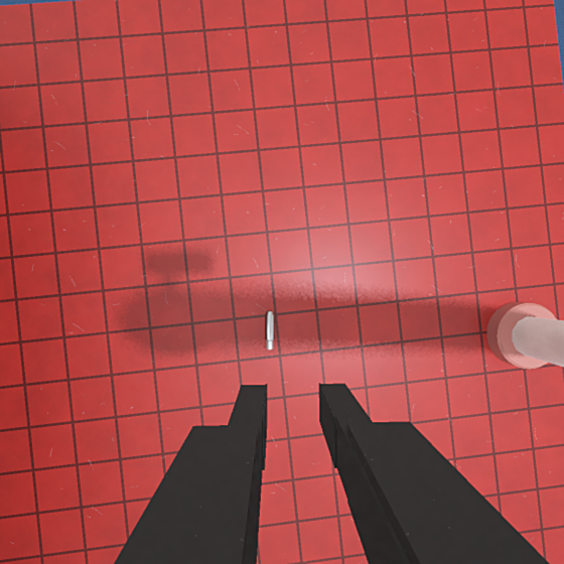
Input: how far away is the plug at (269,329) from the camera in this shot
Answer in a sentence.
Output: Along the camera's viewing axis, the plug at (269,329) is 34.3 centimeters out.
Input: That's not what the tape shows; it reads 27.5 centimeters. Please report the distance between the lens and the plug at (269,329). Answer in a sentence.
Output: Along the camera's viewing axis, the plug at (269,329) is 27.5 centimeters out.
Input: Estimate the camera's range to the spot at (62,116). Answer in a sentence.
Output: The range from the camera to the spot at (62,116) is 28.1 centimeters.
